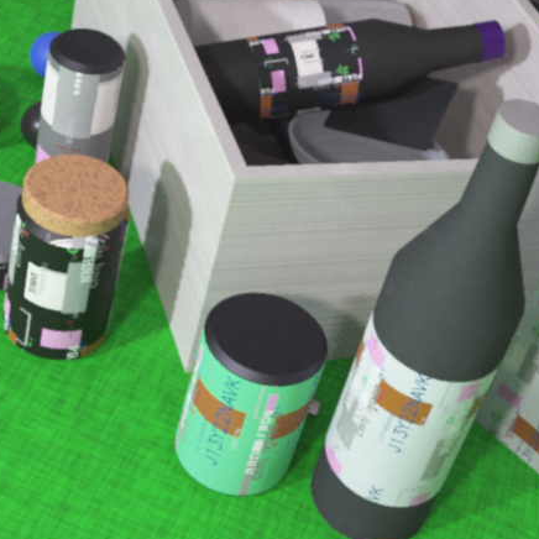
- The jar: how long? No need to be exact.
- It's about 13 cm long.
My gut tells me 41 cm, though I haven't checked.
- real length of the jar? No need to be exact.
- It comes to about 13 cm.
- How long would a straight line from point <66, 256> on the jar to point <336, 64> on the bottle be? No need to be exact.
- Looks like 25 cm.
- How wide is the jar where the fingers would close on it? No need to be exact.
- Somewhere near 7 cm.
